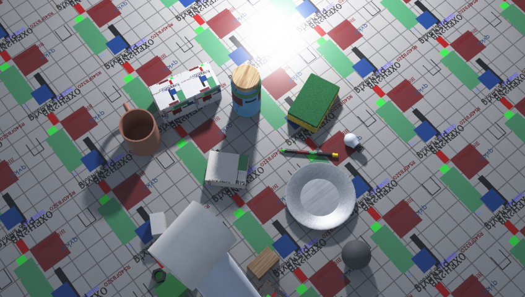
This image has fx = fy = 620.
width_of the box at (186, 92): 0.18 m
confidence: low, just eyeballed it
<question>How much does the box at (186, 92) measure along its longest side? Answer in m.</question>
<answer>0.14 m</answer>
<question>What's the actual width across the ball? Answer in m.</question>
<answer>0.06 m</answer>
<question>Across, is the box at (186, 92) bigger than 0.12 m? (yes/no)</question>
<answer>no</answer>
